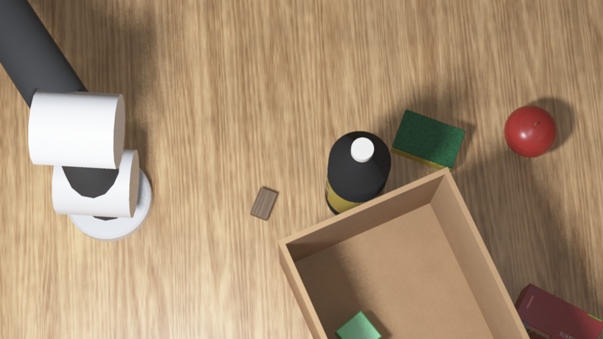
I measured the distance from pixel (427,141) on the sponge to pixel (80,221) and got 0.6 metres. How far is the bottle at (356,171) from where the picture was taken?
Roughly 1.95 metres.
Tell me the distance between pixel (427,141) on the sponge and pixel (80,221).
0.6 metres.
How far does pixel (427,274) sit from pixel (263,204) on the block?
Roughly 0.3 metres.
